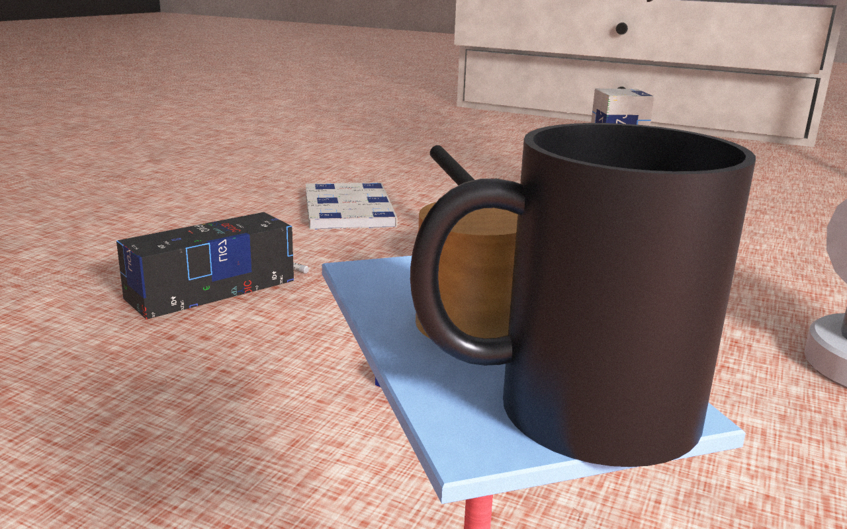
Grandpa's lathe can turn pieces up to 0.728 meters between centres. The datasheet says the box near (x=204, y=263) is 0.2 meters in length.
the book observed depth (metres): 1.205
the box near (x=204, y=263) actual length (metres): 0.2
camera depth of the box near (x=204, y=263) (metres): 0.875
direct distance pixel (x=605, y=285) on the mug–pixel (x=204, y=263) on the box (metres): 0.709
